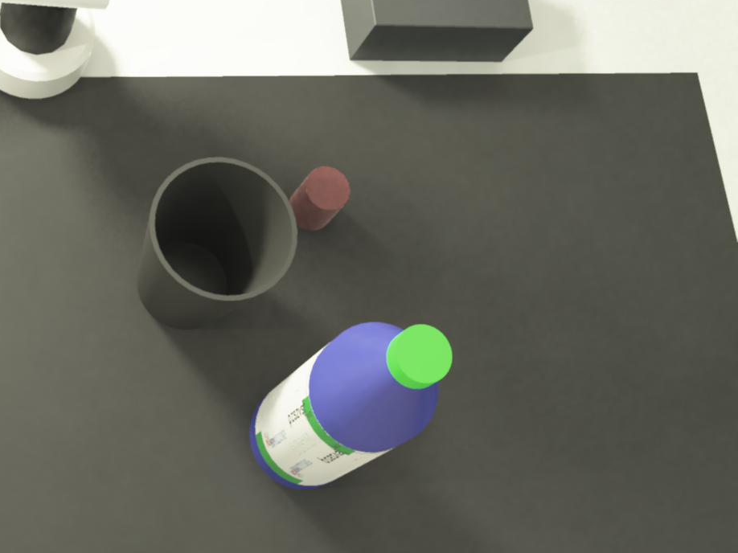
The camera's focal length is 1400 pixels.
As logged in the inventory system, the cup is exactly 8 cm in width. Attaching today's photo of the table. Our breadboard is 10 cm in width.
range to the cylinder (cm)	85
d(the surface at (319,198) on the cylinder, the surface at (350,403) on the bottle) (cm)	19
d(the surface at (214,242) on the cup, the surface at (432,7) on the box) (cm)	21
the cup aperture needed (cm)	8
